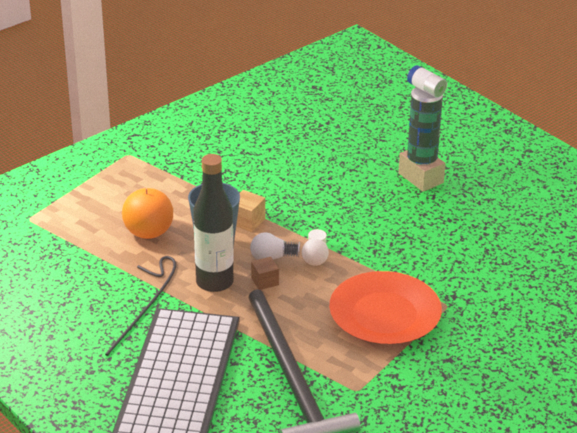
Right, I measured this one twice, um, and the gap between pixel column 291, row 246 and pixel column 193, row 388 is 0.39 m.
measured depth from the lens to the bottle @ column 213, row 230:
2.58 m
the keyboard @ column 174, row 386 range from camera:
2.44 m
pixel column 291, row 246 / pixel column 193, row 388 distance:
0.39 m
